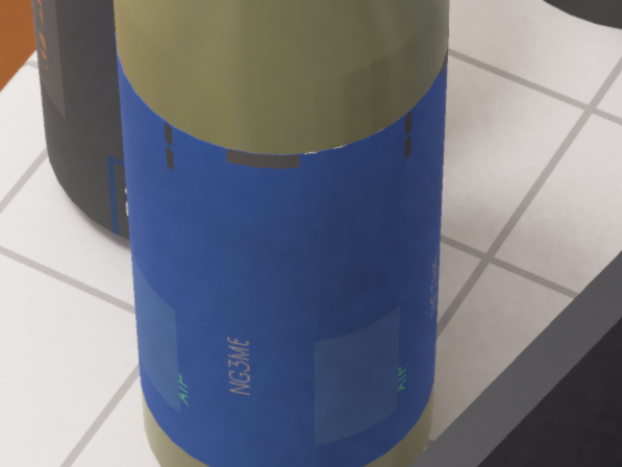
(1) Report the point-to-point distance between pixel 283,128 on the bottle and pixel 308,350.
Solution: About 65 mm.
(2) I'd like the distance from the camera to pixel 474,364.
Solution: About 700 mm.
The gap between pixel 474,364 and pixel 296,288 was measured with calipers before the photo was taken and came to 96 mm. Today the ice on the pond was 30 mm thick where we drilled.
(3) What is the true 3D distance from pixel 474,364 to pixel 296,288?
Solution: 96 mm.
